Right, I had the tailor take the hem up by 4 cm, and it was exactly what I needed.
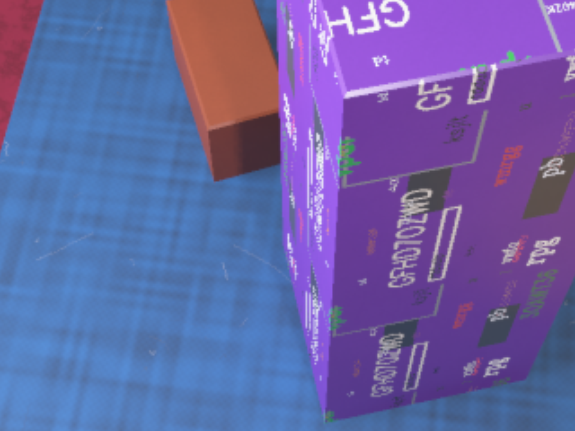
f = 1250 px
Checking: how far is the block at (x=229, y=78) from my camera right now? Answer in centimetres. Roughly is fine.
about 42 cm
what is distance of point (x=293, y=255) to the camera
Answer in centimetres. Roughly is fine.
about 40 cm
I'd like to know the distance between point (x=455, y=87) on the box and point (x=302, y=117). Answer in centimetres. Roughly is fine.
about 7 cm
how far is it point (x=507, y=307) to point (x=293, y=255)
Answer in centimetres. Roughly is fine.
about 8 cm
